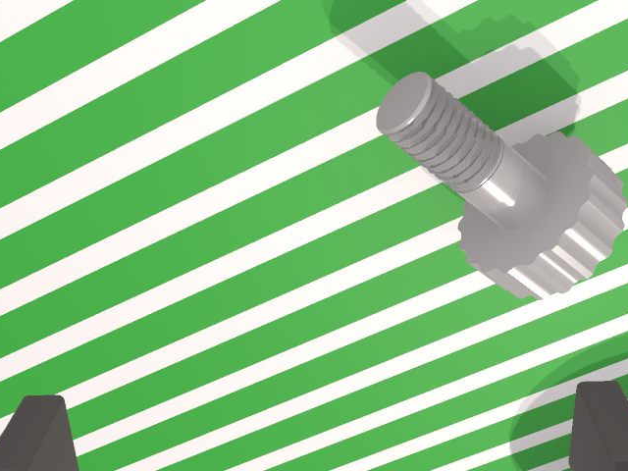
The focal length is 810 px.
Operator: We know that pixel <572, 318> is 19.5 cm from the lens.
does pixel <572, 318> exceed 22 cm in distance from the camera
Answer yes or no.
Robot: No
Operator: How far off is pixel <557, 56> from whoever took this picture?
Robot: 14.9 cm
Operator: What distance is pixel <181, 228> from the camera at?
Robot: 16.8 cm
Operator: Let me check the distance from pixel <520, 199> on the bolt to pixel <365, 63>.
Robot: 3.7 cm
